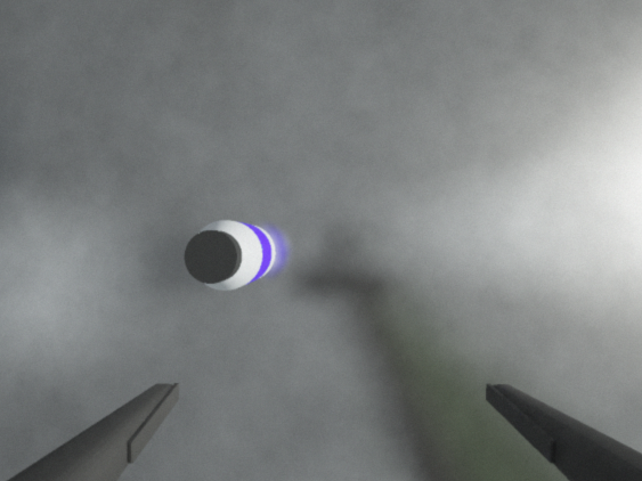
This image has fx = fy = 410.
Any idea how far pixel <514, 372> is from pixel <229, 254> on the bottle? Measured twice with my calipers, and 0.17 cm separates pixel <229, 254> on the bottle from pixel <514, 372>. Roughly 23 cm. The 0.17 cm figure must have the wrong number or unit.
